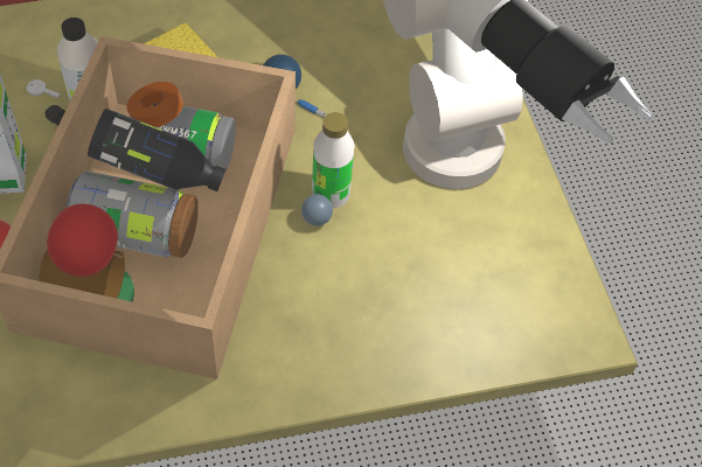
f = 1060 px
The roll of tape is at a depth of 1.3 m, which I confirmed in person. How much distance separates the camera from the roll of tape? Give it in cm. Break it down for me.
Distance from the camera ≈ 130.0 cm (as stated)
So the depth is 130.0 cm.
